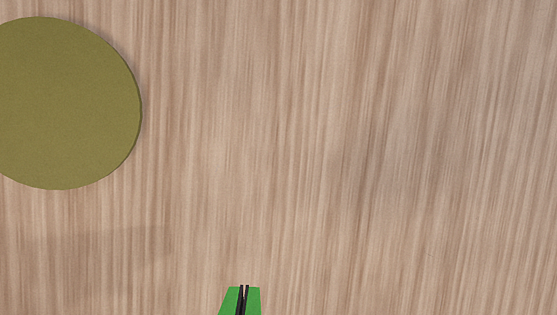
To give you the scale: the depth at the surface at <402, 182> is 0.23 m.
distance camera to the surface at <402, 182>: 0.23 m.
